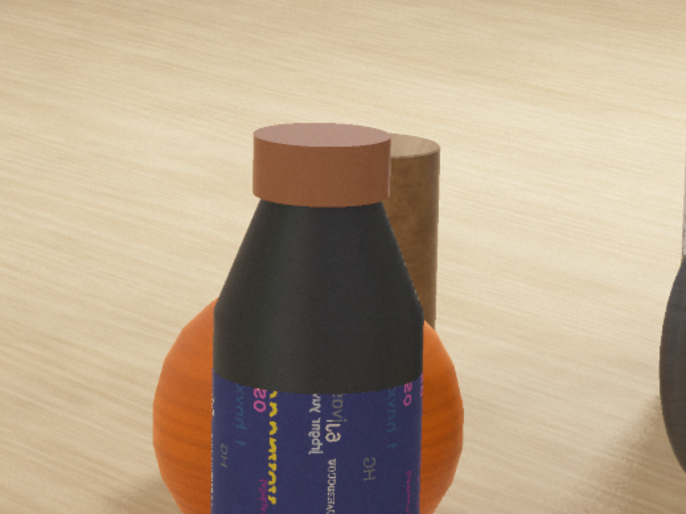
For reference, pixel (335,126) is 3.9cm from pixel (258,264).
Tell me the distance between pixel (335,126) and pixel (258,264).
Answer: 3.9cm
